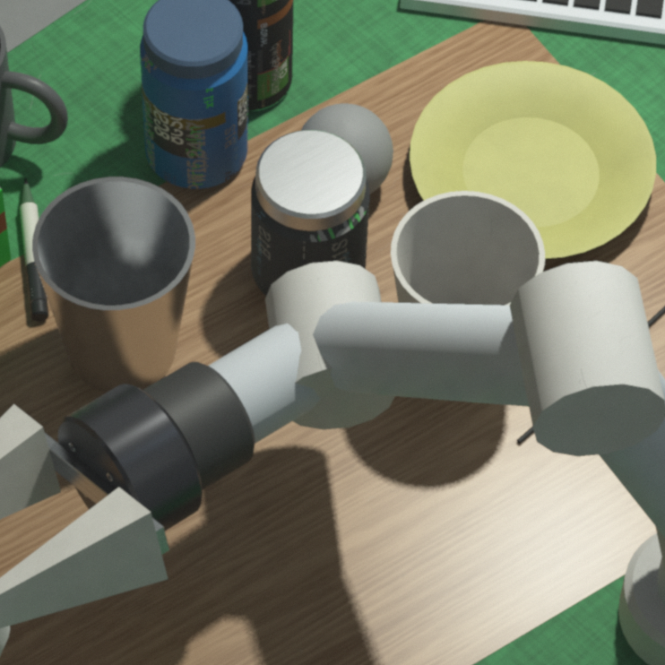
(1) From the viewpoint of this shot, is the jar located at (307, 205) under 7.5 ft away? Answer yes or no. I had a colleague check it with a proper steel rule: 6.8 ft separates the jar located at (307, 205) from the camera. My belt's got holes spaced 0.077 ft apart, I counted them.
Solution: Yes.
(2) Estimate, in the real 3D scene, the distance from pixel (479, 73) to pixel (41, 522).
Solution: I get 1.7 ft.
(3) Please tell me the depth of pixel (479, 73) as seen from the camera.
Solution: The depth is 7.5 ft.
